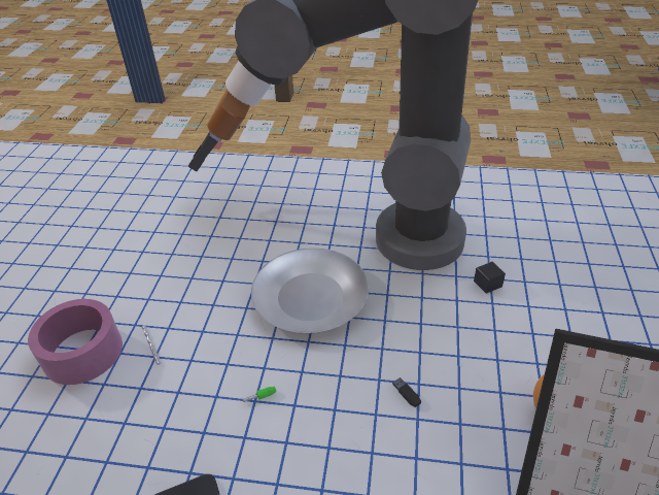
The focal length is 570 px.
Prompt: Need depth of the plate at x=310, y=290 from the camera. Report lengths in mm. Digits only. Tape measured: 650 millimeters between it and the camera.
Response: 650

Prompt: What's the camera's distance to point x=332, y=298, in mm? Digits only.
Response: 639

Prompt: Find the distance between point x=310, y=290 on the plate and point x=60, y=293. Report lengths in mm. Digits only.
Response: 294

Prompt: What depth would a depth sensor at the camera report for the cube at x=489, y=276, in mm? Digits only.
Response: 629

